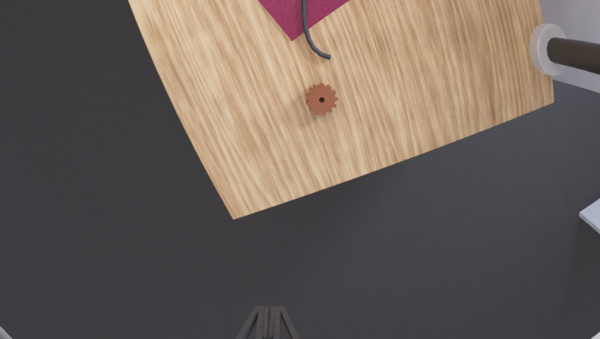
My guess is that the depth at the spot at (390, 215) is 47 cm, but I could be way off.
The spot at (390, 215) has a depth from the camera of 121.2 cm.
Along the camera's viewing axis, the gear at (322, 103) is 38.3 cm out.
